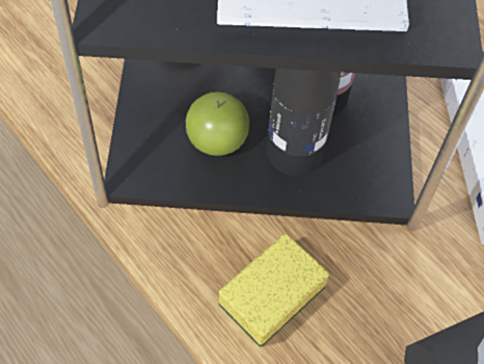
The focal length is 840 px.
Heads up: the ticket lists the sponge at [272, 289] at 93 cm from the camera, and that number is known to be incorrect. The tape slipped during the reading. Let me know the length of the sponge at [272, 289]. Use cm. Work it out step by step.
Depth ≈ 79.5 cm
Opposite edges: (236, 323), (308, 254)
Size in pixels = √((308 − 236)² + (323 − 254)²) = 100 px
Real size = depth × size in pixels / focal length = 79.5 × 100 / 840 = 9.5 cm
